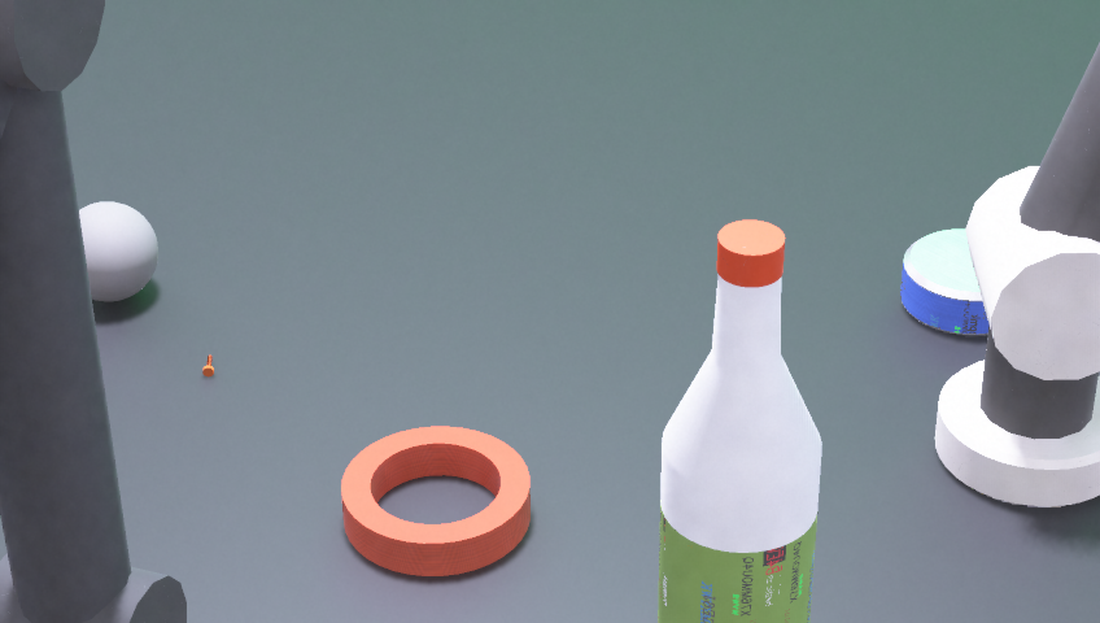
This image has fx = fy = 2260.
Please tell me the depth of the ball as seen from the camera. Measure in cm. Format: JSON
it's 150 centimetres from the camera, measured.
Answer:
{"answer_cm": 150}
